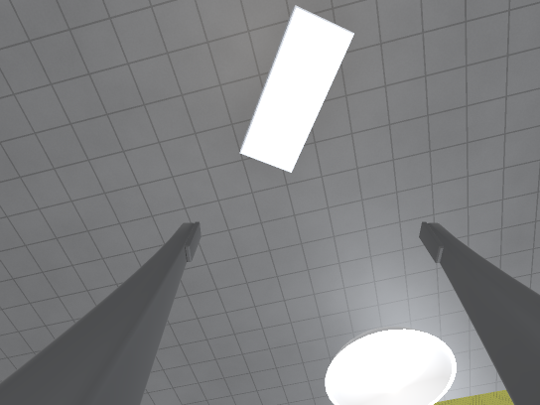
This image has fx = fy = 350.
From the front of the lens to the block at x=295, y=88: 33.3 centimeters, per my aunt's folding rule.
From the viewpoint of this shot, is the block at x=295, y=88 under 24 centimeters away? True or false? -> false
